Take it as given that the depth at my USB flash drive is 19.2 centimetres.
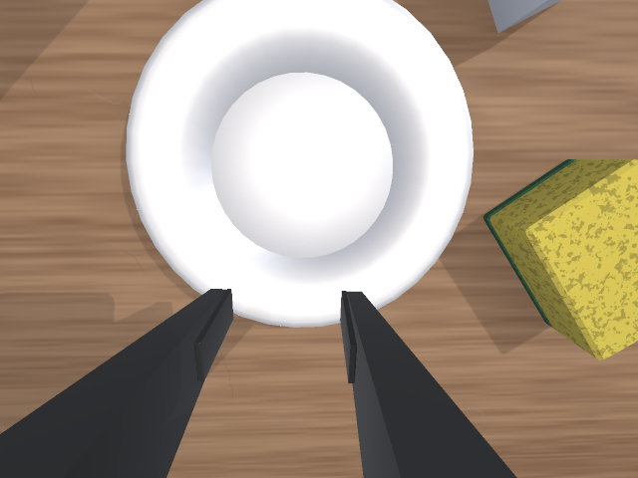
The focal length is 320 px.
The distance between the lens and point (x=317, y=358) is 20.4 centimetres.
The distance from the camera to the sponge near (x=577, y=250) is 14.8 centimetres.
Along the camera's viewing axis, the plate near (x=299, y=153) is 16.9 centimetres out.
